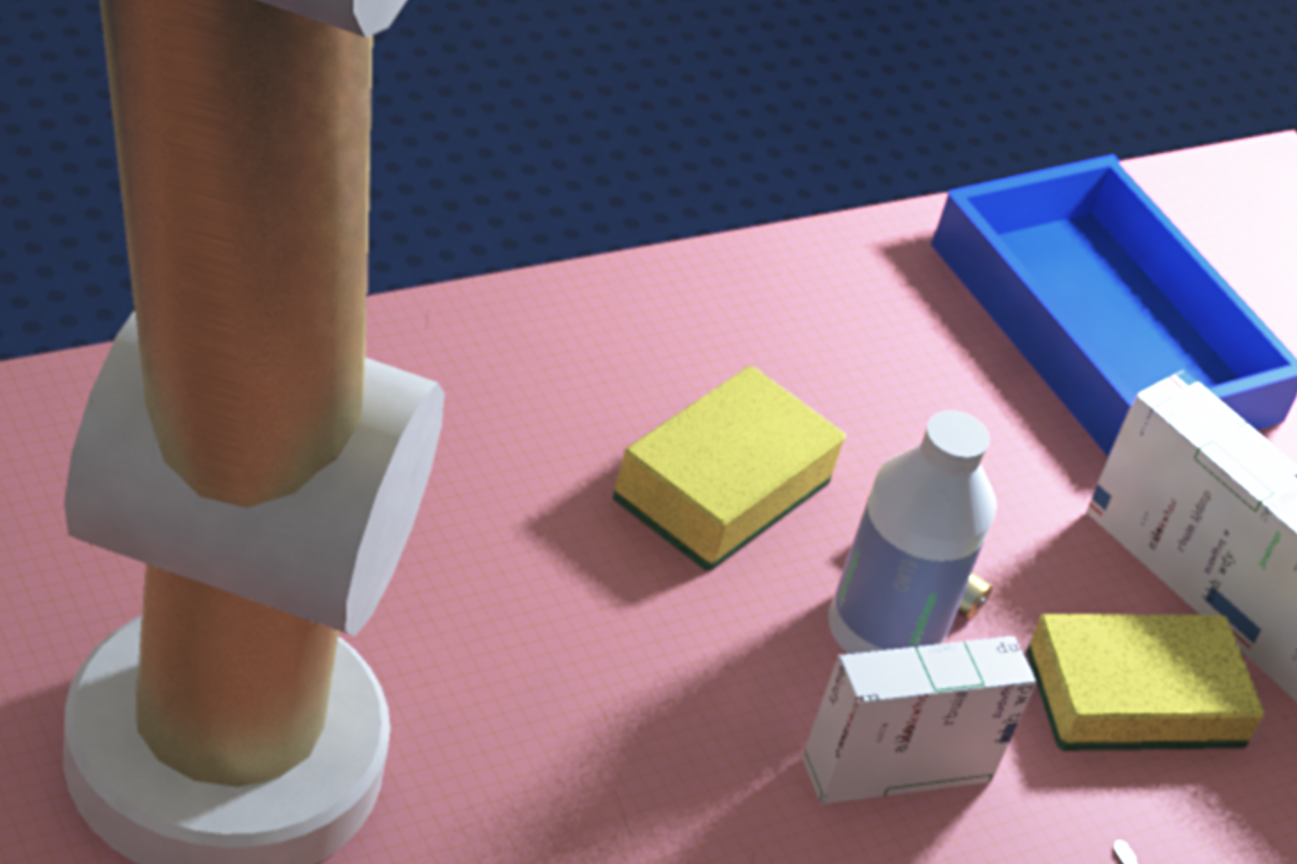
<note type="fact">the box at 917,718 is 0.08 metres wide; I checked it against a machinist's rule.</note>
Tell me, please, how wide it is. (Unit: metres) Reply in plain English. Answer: 0.08 metres
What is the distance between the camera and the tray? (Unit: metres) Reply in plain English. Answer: The camera is 1.25 metres from the tray.
